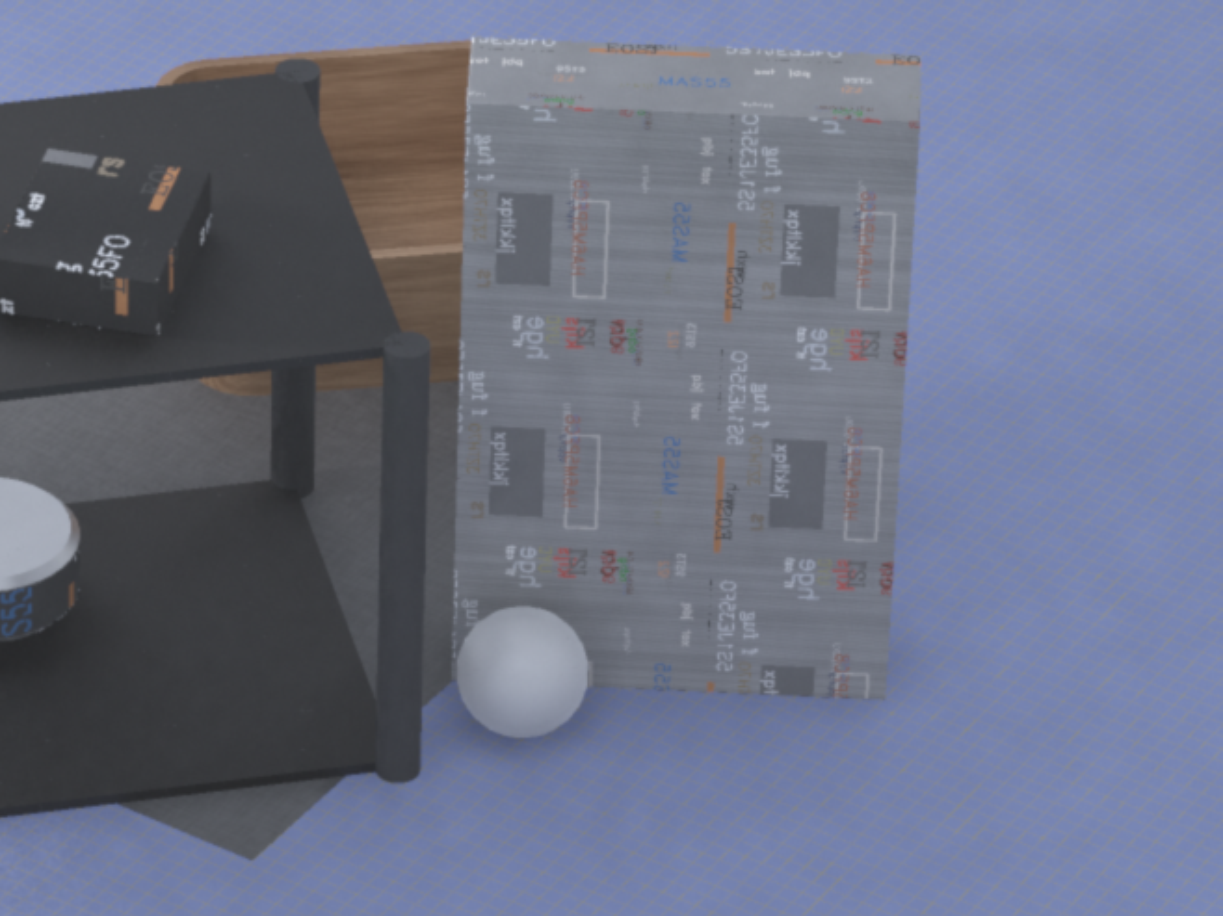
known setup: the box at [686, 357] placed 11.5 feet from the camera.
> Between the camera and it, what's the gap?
You said it's 11.5 feet.
